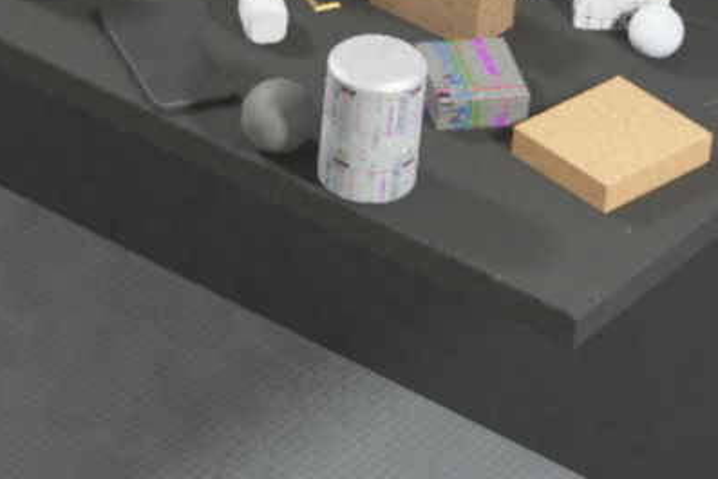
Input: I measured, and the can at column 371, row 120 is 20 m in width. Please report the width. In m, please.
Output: About 0.07 m, going by the photo. Is 20 m a typo?
